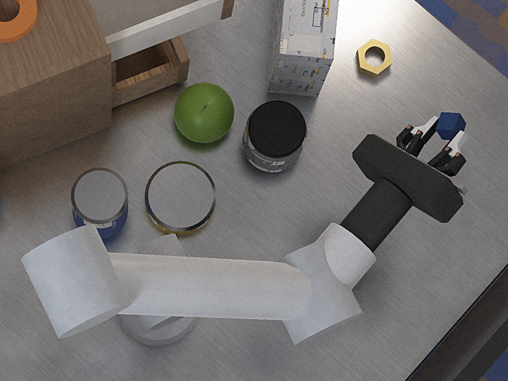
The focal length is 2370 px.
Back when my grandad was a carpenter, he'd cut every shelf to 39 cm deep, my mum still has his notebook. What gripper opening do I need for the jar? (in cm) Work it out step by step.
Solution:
Depth ~ 275.0 cm
Edges: (245, 127), (304, 144)
Span in the image = sqrt((304 - 245)**2 + (144 - 127)**2) = 61 px
True span = depth * span in the image / focal length = 275.0 * 61 / 2370 = 7.1 cm
